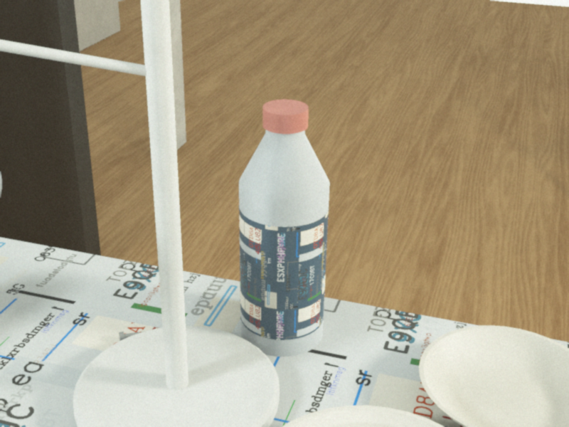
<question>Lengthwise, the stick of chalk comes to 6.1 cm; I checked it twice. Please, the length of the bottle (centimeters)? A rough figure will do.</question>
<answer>18 cm</answer>
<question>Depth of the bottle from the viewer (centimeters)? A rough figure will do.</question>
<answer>53 cm</answer>
